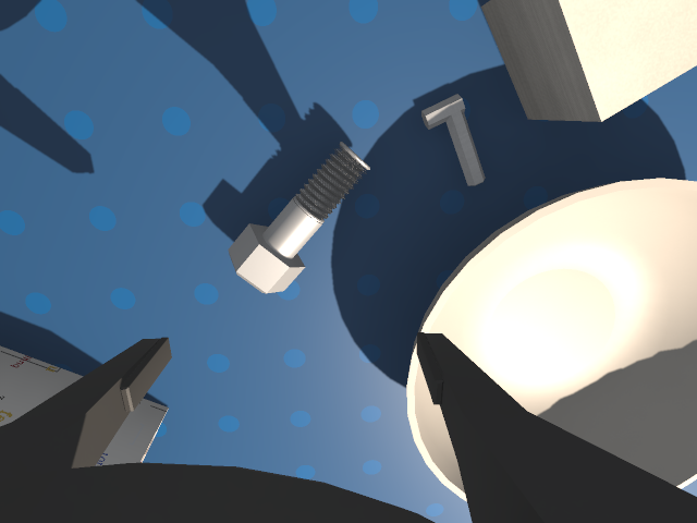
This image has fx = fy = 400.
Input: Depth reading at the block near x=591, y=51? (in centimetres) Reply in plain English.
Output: I'd say 11.4cm.
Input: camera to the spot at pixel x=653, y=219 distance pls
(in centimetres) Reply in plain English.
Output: It's 16.2cm away.
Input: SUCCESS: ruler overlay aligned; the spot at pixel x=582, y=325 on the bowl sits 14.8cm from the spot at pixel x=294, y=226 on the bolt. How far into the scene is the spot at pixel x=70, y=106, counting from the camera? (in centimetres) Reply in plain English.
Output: 15.3cm from the camera.
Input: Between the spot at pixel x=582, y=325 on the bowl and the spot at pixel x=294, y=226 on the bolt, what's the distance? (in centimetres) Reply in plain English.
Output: Using the given value, 14.8cm.
